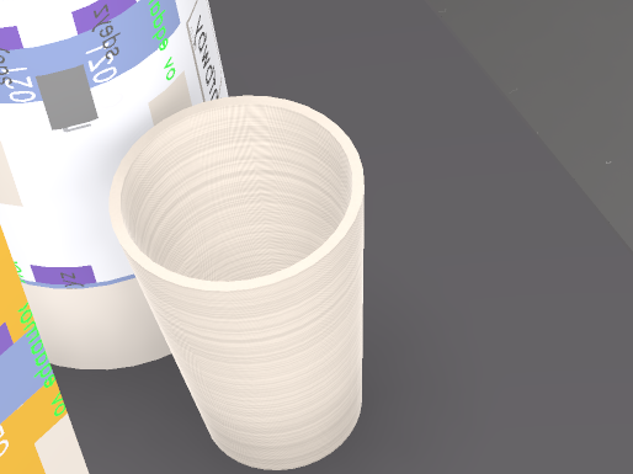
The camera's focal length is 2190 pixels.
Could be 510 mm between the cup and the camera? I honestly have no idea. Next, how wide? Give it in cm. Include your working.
Depth ≈ 57.2 cm
Opposite edges: (160, 327), (362, 232)
Apparent size = √((362 − 160)² + (327 − 232)²) = 223 px
Real size = depth × apparent size / focal length = 57.2 × 223 / 2190 = 5.8 cm
